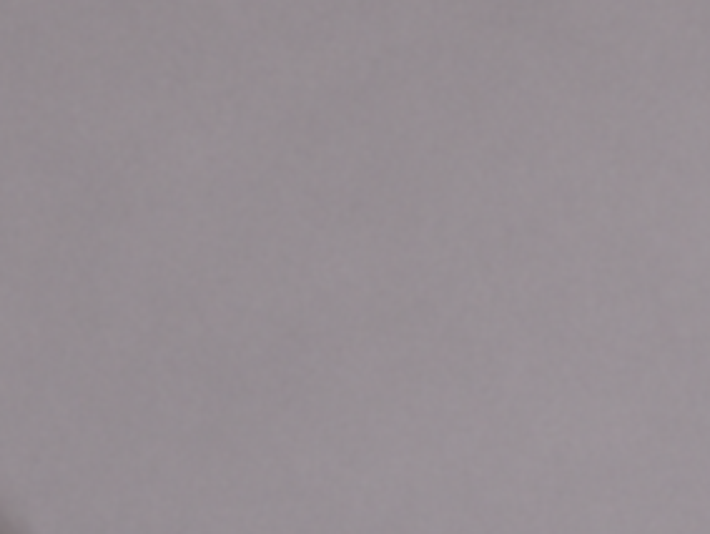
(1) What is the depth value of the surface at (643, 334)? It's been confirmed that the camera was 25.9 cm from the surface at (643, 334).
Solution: 25.9 cm
